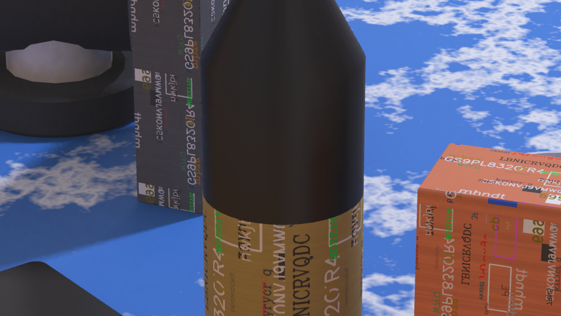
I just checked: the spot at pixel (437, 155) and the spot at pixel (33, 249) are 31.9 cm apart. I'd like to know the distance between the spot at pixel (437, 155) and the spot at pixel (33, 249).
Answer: 31.9 cm
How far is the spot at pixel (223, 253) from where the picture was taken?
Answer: 106.8 cm
